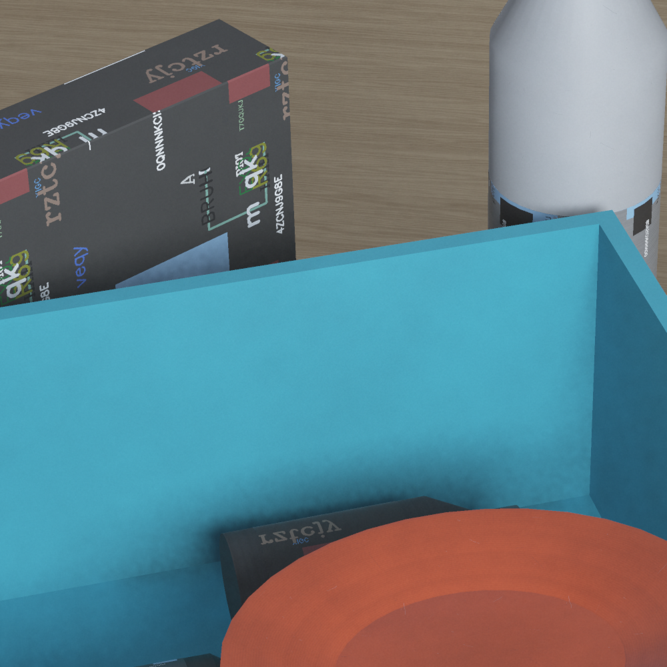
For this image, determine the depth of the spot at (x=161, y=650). ~1.29 m
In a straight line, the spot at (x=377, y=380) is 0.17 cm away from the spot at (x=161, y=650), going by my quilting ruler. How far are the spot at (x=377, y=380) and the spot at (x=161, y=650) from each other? 0.17 cm can't be right. It looks like about 0.17 m.
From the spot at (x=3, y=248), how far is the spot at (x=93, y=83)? ~0.11 m
